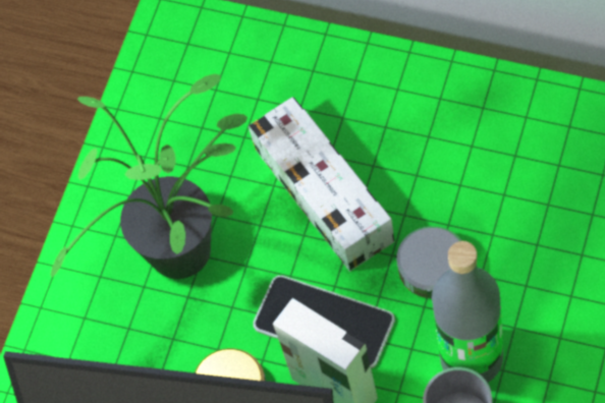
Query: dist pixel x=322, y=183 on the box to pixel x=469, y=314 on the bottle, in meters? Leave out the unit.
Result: 0.33
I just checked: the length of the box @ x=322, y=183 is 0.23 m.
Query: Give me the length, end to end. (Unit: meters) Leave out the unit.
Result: 0.23
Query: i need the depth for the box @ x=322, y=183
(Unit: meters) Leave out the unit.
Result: 2.42
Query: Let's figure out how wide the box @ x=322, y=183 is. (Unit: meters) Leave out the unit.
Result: 0.08
